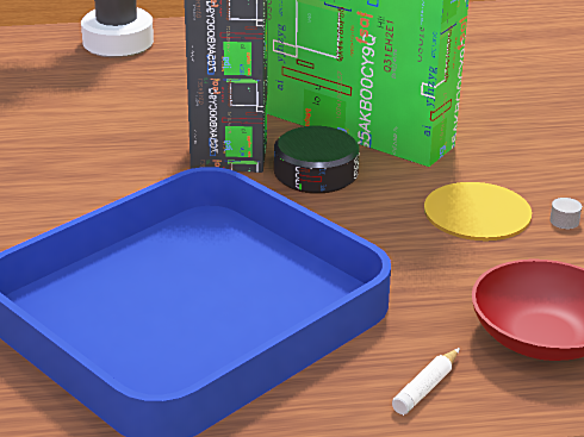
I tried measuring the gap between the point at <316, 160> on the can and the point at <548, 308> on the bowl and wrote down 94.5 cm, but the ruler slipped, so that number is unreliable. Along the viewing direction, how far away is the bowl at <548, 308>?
Around 102.5 cm.
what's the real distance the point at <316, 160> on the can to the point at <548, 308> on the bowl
Around 27.8 cm.
